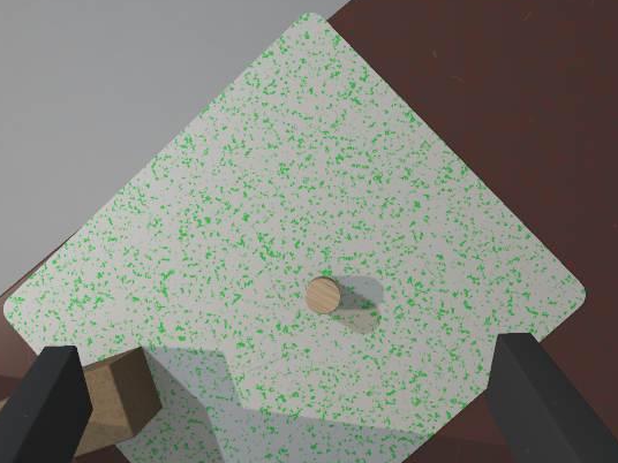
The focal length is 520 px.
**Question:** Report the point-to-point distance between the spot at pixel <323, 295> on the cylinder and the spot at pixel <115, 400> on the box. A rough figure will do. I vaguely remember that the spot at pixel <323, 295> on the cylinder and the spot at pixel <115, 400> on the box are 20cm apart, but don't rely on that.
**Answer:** around 16cm

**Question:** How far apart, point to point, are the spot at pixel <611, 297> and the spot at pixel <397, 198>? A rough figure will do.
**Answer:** around 17cm

